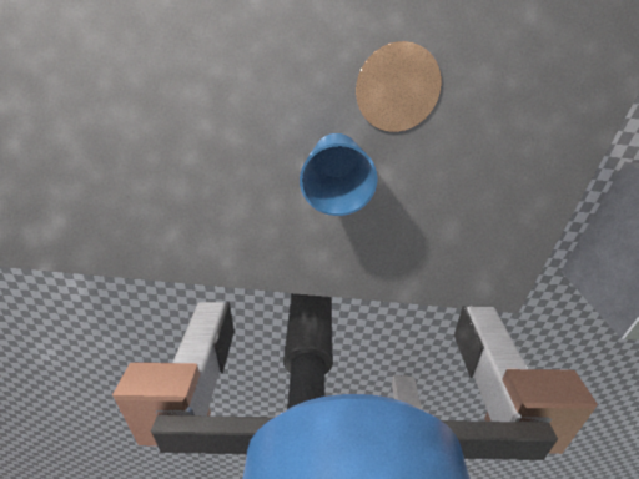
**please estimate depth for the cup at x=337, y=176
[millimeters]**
Approx. 472 millimetres.

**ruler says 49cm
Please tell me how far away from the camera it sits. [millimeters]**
490 millimetres.

